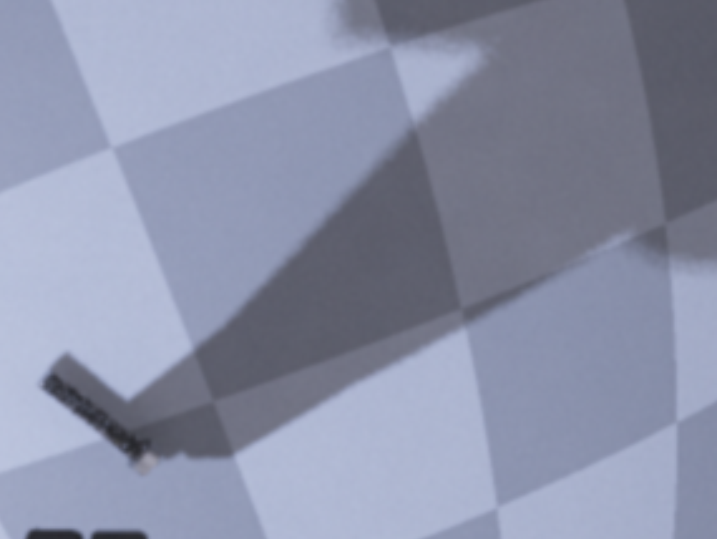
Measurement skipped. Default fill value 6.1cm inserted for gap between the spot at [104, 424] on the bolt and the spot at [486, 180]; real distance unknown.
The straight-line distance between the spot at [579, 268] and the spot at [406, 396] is 4.1cm.
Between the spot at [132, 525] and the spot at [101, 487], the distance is 1cm.
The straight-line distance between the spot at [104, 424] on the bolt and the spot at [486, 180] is 7.8cm.
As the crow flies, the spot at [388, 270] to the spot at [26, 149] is 6.3cm.
